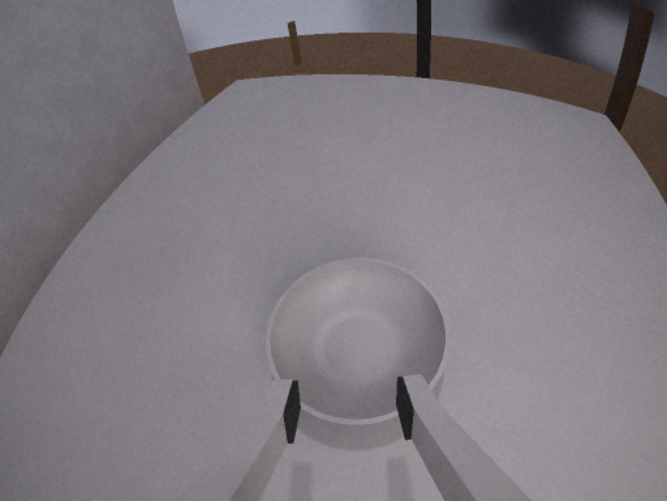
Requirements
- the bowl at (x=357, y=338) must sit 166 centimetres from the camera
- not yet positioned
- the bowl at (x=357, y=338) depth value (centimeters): 21
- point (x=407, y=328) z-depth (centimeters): 21
